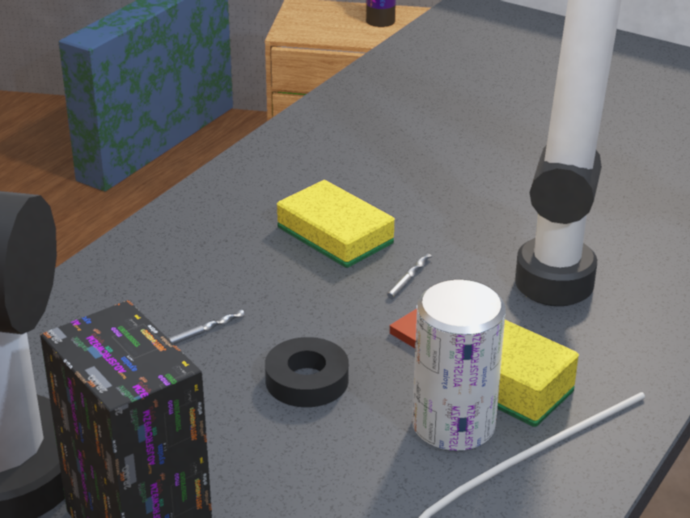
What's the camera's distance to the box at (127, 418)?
About 850mm

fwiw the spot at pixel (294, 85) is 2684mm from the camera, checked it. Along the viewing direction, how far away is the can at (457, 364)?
About 997mm

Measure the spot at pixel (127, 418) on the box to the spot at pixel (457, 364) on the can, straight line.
About 266mm

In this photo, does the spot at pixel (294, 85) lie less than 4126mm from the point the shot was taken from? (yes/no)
Yes

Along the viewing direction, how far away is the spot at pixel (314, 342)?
About 1133mm

